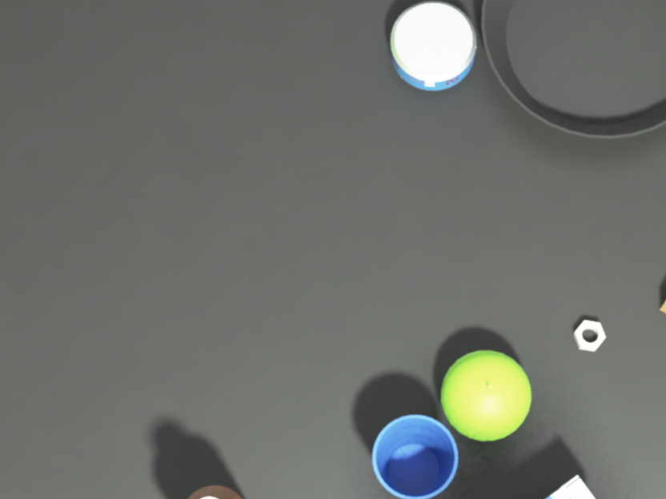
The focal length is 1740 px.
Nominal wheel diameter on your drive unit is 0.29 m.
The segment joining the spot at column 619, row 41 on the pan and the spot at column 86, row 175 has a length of 0.55 m.
